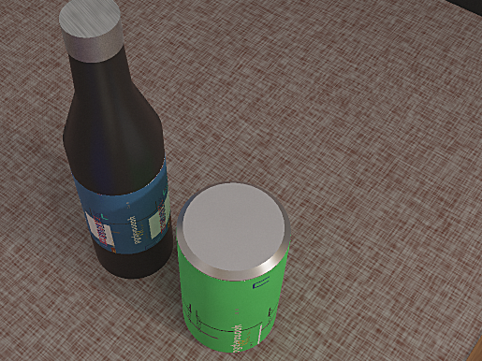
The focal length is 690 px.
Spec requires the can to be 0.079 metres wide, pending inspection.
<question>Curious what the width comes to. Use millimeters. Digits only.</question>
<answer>61</answer>
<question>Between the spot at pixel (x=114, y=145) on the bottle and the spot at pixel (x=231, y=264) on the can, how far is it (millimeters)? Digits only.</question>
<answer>93</answer>
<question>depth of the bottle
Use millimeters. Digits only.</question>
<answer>386</answer>
